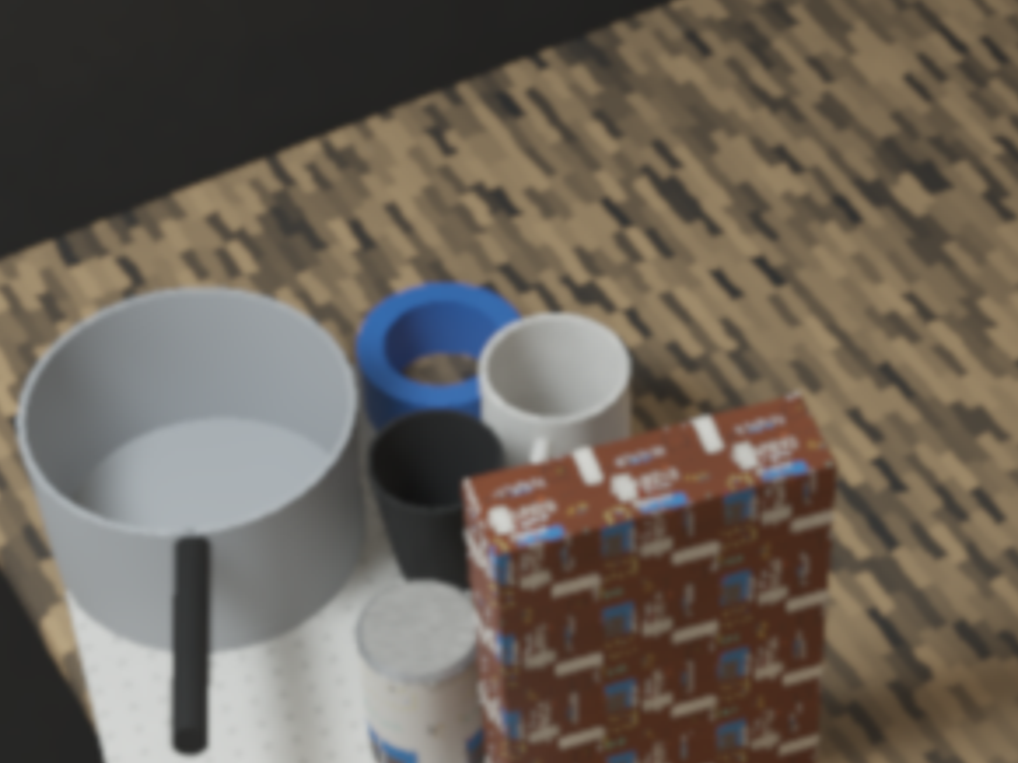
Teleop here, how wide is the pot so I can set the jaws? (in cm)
Around 21 cm across.

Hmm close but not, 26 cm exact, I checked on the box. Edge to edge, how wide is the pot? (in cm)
From what you told me, 26 cm.

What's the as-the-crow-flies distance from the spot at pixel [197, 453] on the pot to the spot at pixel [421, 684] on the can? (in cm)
41 cm

